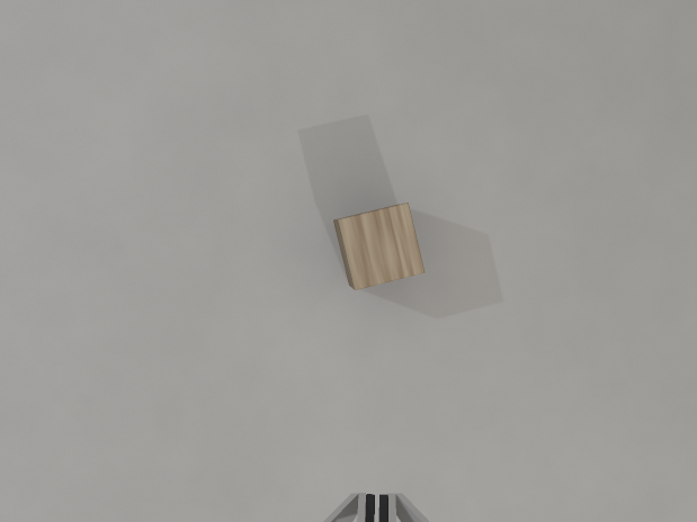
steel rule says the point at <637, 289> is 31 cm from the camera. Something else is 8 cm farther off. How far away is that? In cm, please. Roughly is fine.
It works out to 39 cm.
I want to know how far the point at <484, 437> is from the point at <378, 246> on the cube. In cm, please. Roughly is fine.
I get 9 cm.
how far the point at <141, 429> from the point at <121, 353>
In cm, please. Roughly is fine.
I get 3 cm.
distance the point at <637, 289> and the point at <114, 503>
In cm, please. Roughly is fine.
I get 21 cm.
